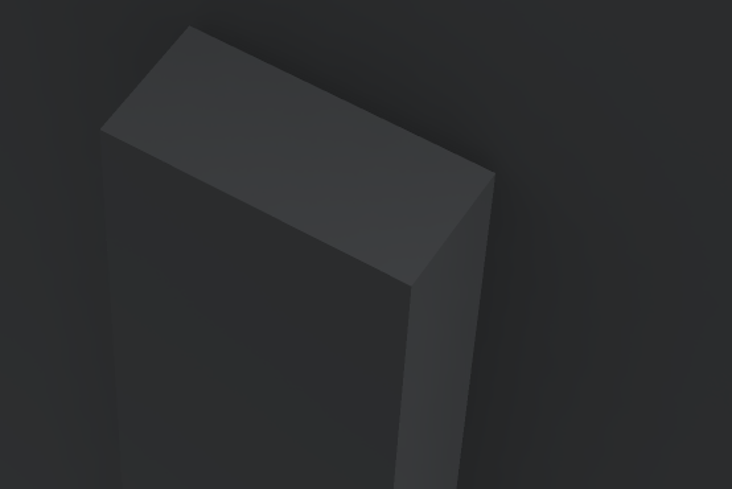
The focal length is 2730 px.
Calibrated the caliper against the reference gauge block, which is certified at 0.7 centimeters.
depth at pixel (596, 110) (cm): 39.2
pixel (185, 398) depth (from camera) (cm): 46
